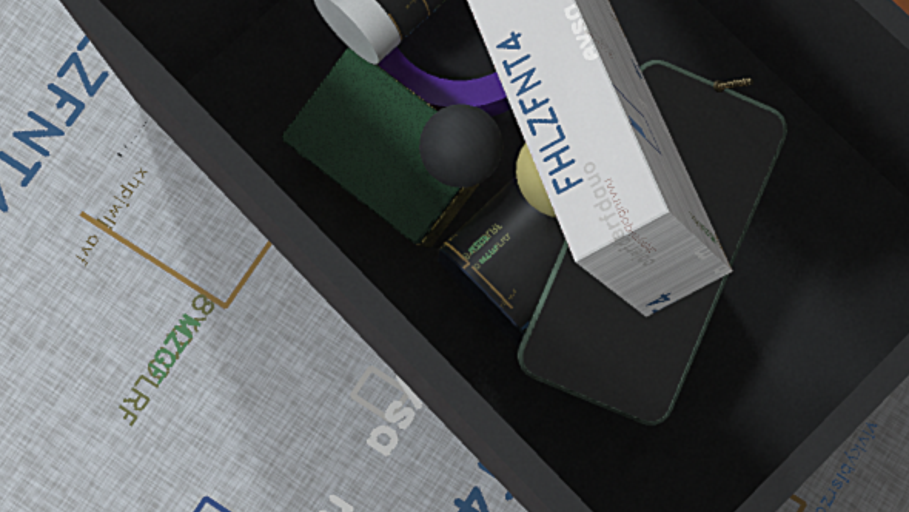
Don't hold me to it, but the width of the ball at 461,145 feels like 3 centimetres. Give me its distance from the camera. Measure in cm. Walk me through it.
Real span: about 3.8 cm
Opposite edges: (419, 146), (501, 146)
Apparent span = 501 - 419 = 82 px
Focal length: about 1950 px
Depth = focal length * real span / apparent span = 1950 * 3.8 / 82 = 90.4 cm
